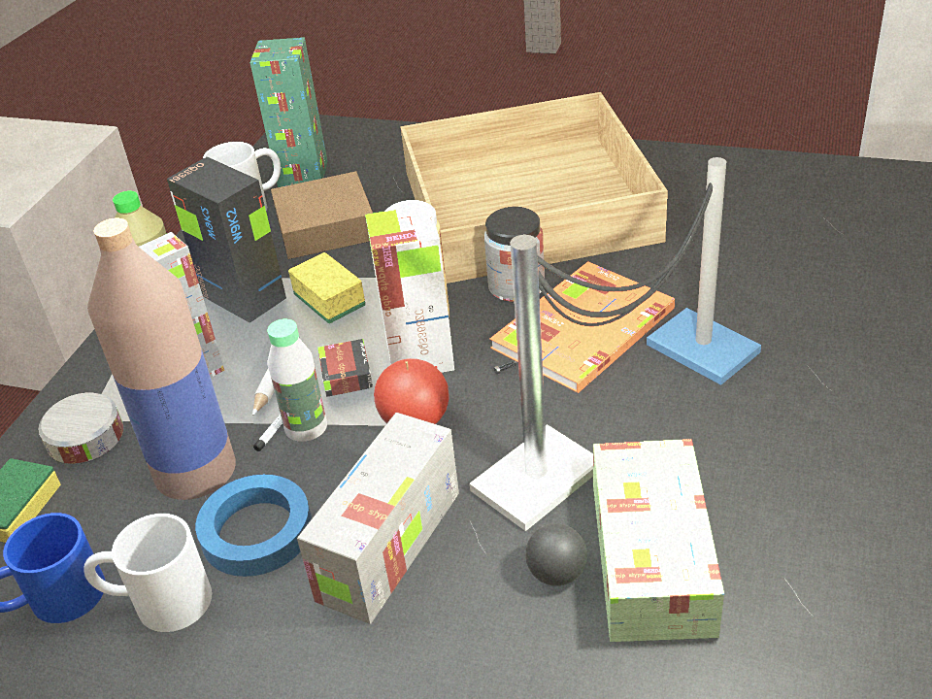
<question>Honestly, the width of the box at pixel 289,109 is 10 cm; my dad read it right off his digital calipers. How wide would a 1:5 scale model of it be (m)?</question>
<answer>0.02</answer>
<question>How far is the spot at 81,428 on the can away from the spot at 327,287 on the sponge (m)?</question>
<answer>0.418</answer>
